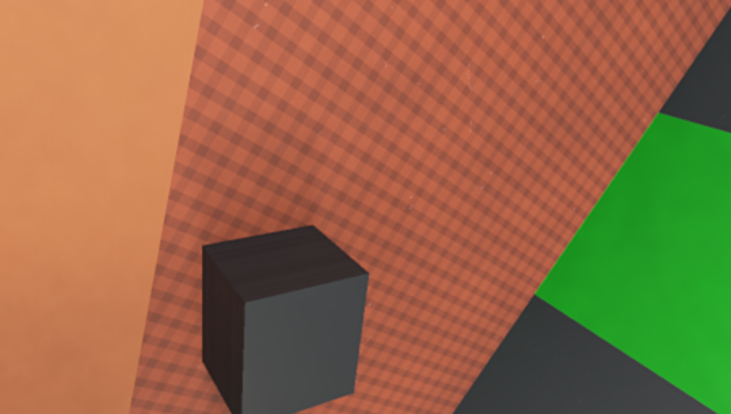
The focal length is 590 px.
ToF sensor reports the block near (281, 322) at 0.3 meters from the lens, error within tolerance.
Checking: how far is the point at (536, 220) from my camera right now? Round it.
0.49 meters from the camera.
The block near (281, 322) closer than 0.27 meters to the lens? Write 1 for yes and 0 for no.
0
